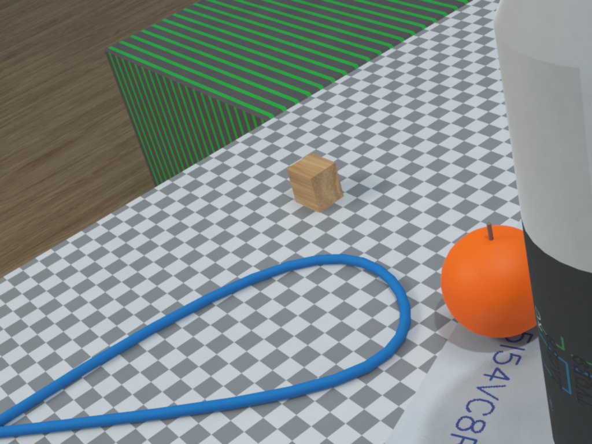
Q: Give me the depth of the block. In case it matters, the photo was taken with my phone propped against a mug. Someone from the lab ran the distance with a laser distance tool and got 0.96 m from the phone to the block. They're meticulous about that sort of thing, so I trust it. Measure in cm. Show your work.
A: Distance from the camera = 96.0 cm (from the question)
There's nothing to calculate: the depth is 96.0 cm.
